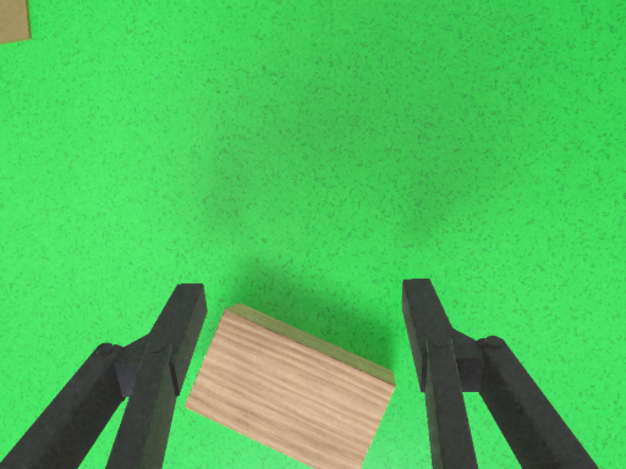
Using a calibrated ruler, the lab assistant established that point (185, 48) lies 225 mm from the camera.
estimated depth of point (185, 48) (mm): 225
